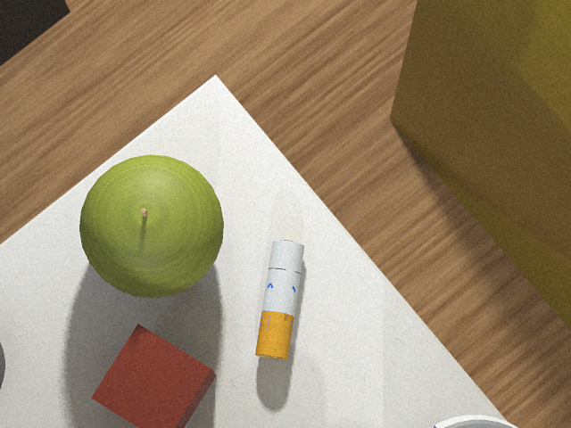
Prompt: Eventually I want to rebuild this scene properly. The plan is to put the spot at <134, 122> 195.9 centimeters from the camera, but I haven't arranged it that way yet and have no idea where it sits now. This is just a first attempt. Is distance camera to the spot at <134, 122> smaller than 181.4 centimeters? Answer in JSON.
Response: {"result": true}

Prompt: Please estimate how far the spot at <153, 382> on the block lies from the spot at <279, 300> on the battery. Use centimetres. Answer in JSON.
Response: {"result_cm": 8.6}

